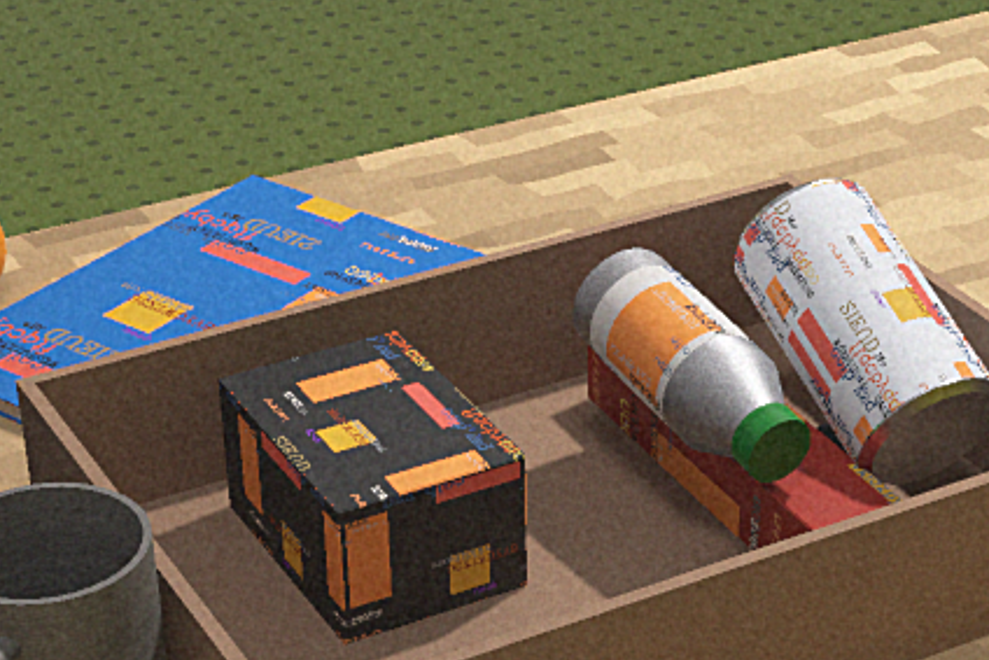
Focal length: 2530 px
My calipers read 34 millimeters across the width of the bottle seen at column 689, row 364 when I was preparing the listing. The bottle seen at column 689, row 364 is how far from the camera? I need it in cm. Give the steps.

Physical size: about 3.4 cm (given)
Edge pixels: (653, 410), (735, 328)
Apparent size = sqrt((735 - 653)^2 + (410 - 328)^2) = 116 px
Depth = focal length * physical size / apparent size = 2530 * 3.4 / 116 = 74.2 cm
